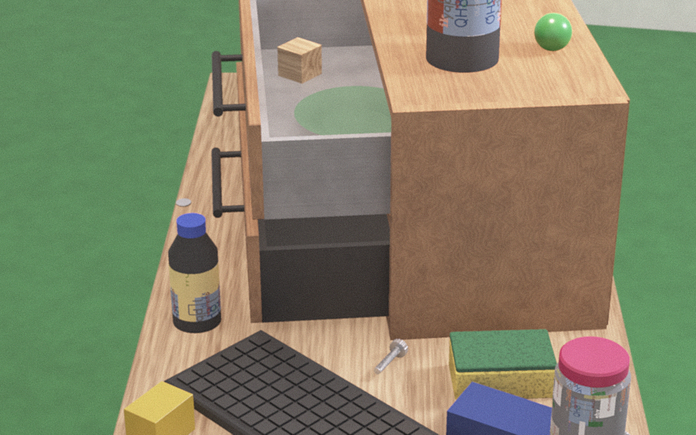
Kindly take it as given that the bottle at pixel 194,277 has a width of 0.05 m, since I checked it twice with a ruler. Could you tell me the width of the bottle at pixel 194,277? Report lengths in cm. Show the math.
Physical size = 5.0 cm (from the question)
No estimate is needed, so the answer is 5.0 cm.
